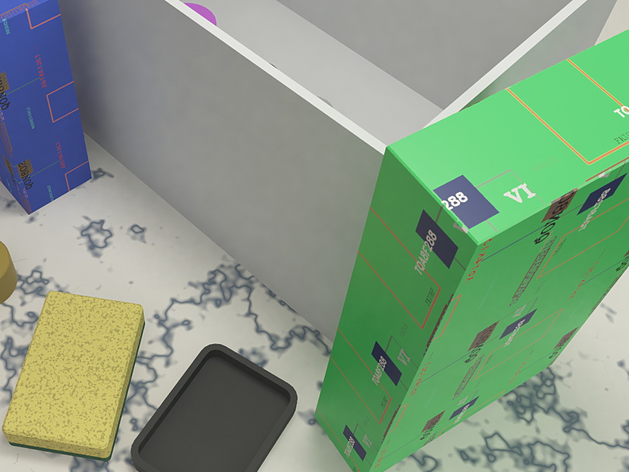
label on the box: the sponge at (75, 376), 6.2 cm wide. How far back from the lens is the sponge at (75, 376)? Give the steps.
Physical size: about 6.2 cm (given)
Opposite edges: (24, 361), (128, 388)
Size in pixels = sqrt((128 - 24)^2 + (388 - 361)^2) = 107 px
Focal length: about 820 px
Depth = focal length * physical size / size in pixels = 820 * 6.2 / 107 = 47.5 cm
